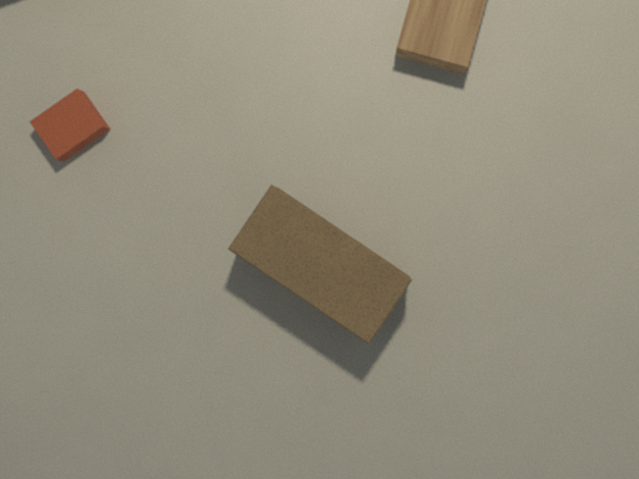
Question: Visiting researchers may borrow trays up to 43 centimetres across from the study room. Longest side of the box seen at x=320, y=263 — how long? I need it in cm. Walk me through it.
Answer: Distance from the camera ≈ 38.6 cm
Opposite edges: (249, 216), (391, 311)
Size in pixels = √((391 - 249)² + (311 - 216)²) = 171 px
Focal length ≈ 800 px
Physical size = distance from the camera · size in pixels / focal length = 38.6 · 171 / 800 = 8.3 cm
